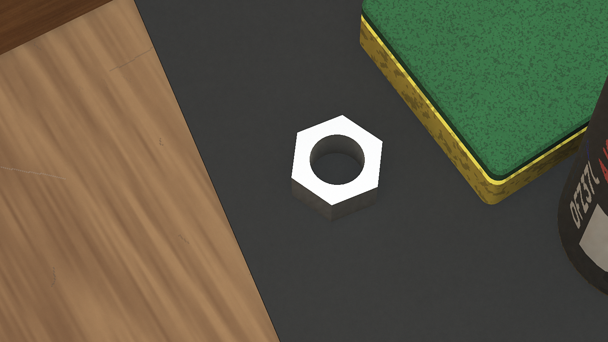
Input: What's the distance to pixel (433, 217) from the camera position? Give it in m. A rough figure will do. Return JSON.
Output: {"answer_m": 0.46}
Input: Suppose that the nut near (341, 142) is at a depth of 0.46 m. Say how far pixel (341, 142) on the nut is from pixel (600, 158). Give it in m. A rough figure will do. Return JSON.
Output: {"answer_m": 0.09}
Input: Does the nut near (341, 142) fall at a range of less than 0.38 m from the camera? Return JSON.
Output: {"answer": false}
